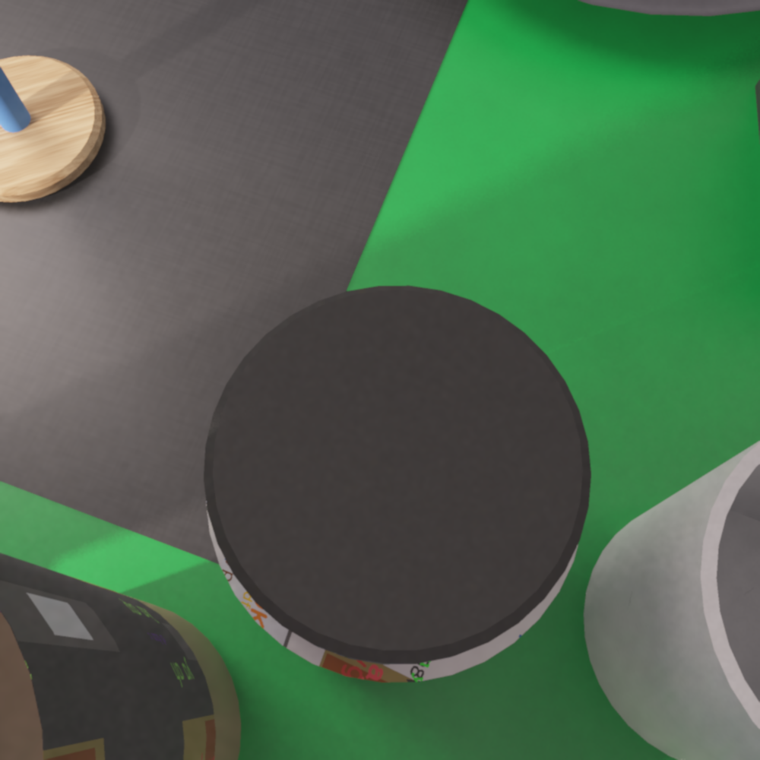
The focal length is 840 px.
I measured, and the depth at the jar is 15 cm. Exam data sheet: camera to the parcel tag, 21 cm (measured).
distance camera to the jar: 15 cm.
